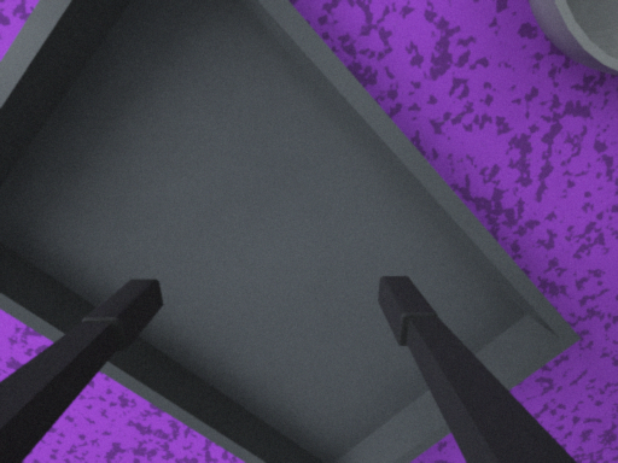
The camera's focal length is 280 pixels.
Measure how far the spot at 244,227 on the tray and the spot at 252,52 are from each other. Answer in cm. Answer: 8cm
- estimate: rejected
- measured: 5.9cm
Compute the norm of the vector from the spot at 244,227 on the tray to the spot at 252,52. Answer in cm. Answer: 5.9cm
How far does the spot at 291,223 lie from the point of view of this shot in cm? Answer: 10.9cm
